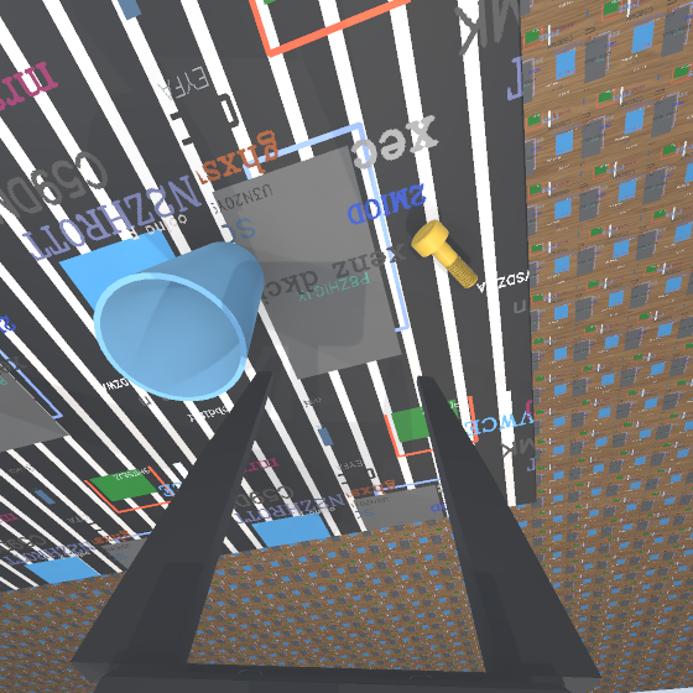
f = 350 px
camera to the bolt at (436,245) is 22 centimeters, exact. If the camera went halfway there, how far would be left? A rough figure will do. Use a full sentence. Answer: That would be 11 centimeters.
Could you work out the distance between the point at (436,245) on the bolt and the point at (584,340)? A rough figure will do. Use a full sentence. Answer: Taking depth into account, the point at (436,245) on the bolt and the point at (584,340) are 123 centimeters apart.
